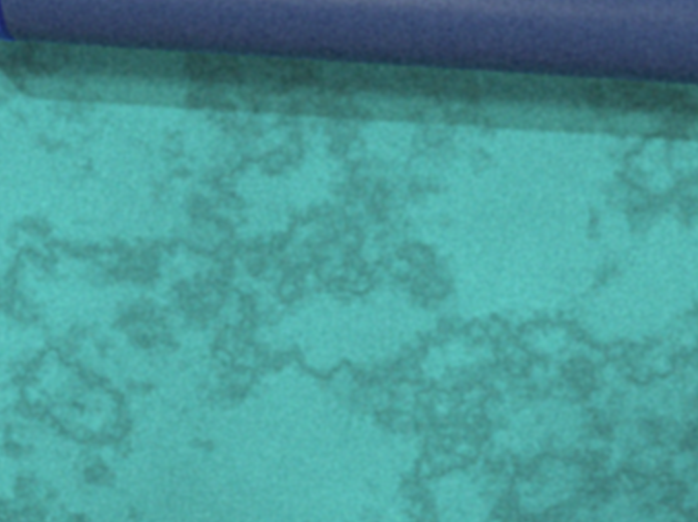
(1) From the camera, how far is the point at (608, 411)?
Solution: Looks like 205 mm.
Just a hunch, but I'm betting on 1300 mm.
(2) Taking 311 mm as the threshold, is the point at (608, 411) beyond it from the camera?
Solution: No.
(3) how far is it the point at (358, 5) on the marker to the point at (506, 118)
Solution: Roughly 36 mm.
